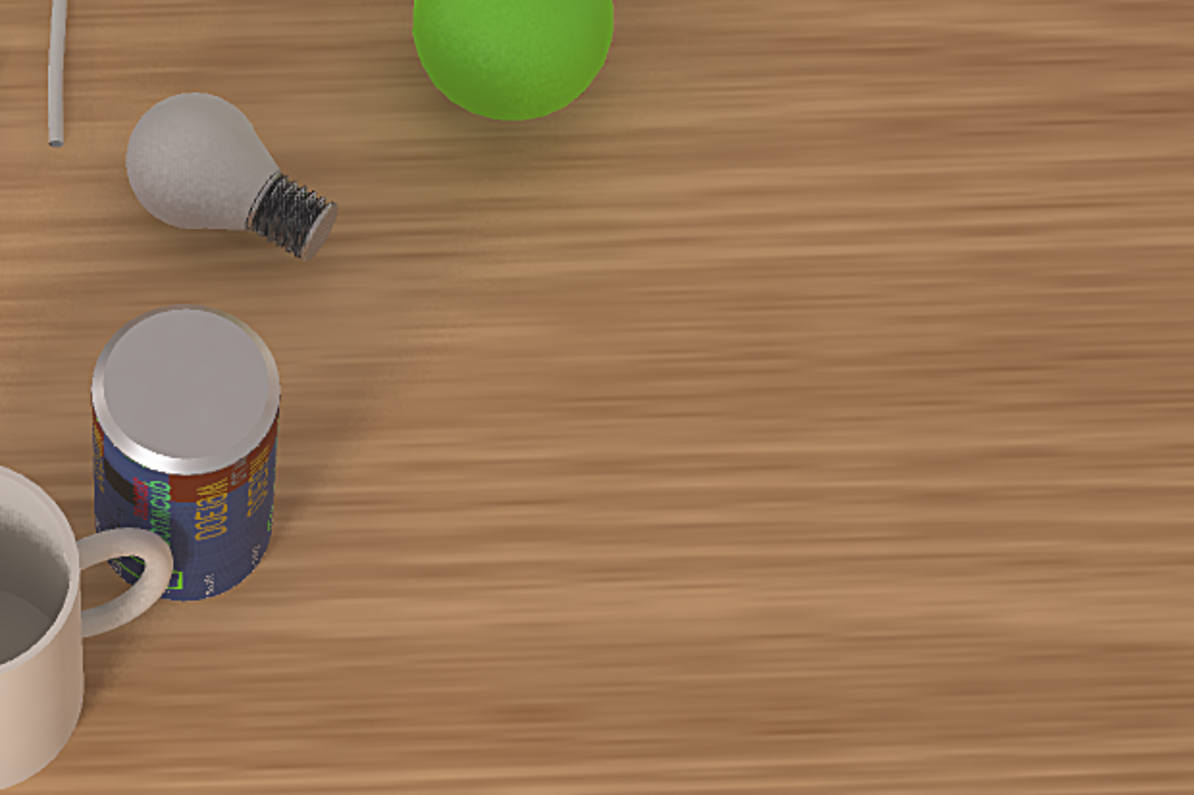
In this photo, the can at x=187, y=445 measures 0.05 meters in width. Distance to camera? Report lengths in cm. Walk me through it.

True size = 5.0 cm (your figure)
Opposite edges: (93, 453), (276, 453)
Size in pixels = 276 − 93 = 183 px
Focal length ≈ 4640 px
Distance = focal length × true size / size in pixels = 4640 × 5.0 / 183 = 126.8 cm
